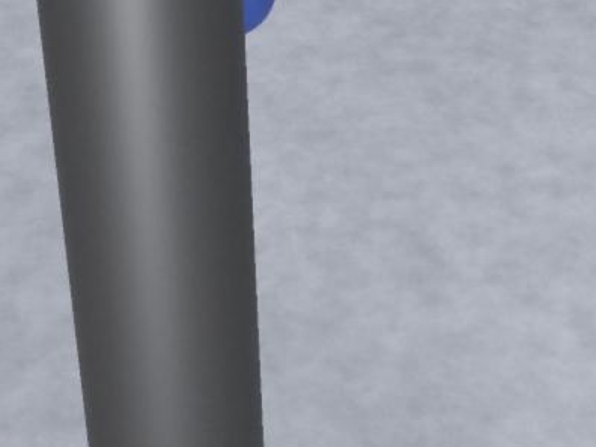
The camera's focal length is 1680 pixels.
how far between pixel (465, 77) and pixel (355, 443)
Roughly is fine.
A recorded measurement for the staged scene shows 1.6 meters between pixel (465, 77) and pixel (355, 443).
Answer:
1.6 meters
